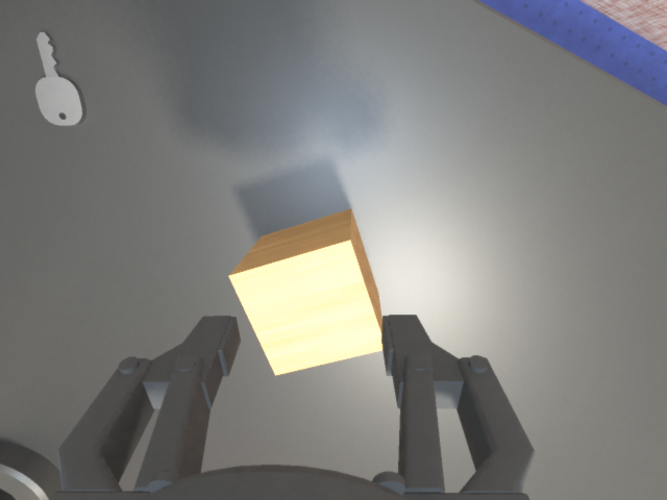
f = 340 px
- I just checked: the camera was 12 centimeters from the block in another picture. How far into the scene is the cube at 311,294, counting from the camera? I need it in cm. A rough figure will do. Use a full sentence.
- The cube at 311,294 sits 16 centimeters from the camera.
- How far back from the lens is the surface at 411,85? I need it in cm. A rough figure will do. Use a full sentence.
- In camera coordinates, the surface at 411,85 has a depth of 18 centimeters.
